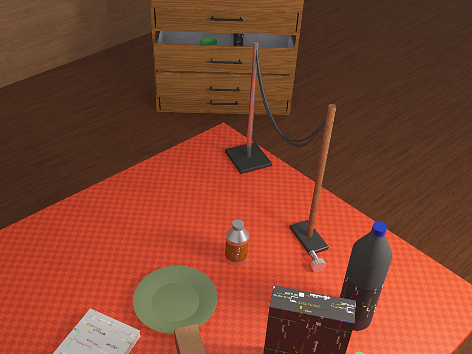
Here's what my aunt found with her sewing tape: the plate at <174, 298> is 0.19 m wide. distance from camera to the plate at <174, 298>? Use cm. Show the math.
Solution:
Actual size = 19.0 cm (your figure)
Endpoints: (134, 310), (215, 287)
Size in pixels = √((215 - 134)² + (310 - 287)²) = 84 px
Focal length ≈ 550 px
Distance from the camera = focal length × actual size / size in pixels = 550 × 19.0 / 84 = 124.4 cm
